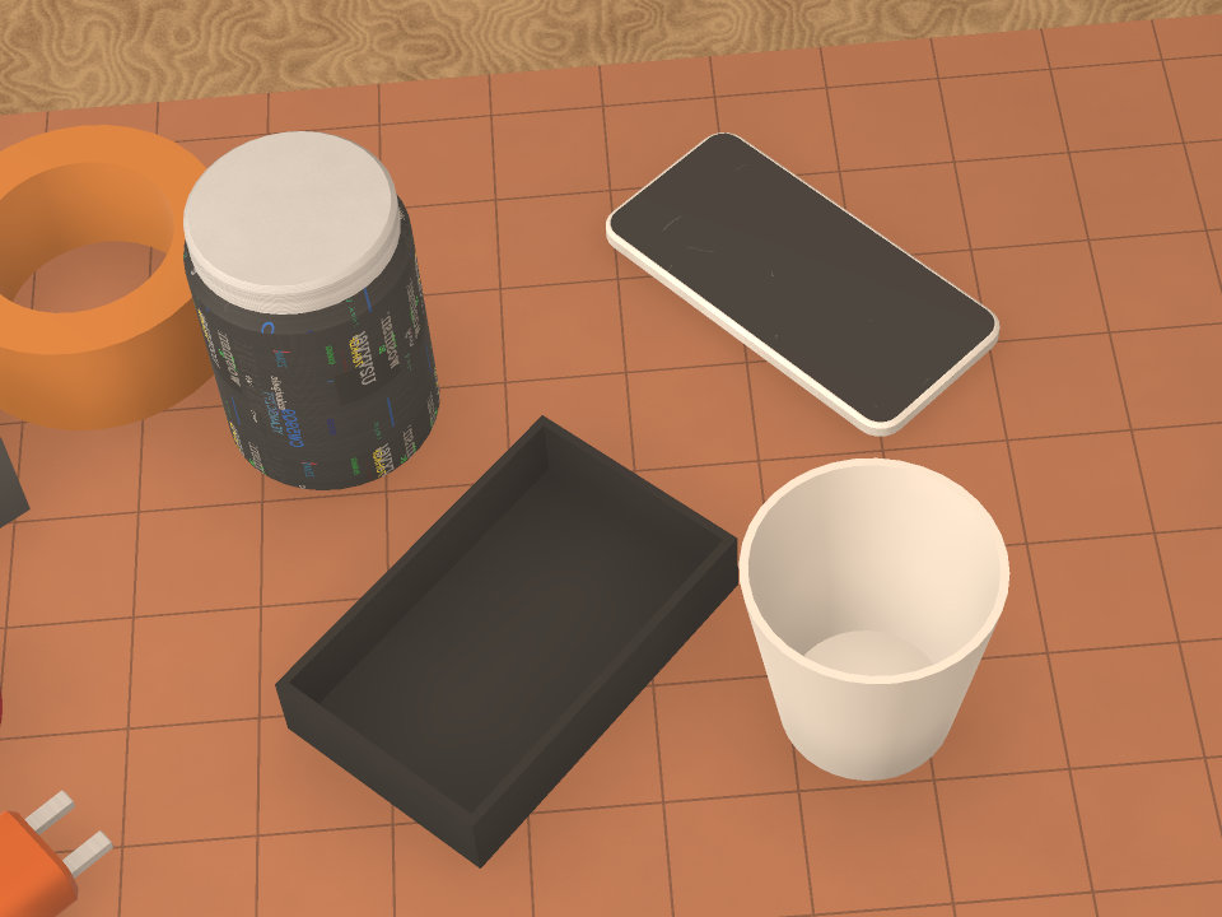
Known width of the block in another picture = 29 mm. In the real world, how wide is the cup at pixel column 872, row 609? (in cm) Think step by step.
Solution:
Depth ≈ 85.6 cm
Edge pixels: (740, 559), (978, 664)
Apparent size = √((978 − 740)² + (664 − 559)²) = 260 px
Focal length ≈ 2630 px
Physical size = depth × apparent size / focal length = 85.6 × 260 / 2630 = 8.5 cm
